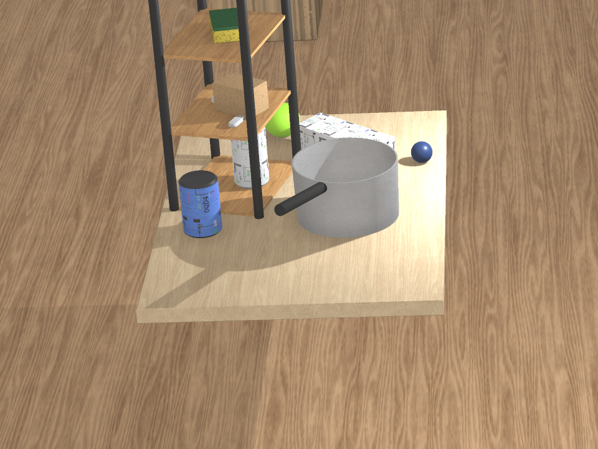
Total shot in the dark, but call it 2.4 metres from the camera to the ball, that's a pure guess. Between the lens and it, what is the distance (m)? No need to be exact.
4.6

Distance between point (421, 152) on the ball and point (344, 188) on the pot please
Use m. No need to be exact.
0.3

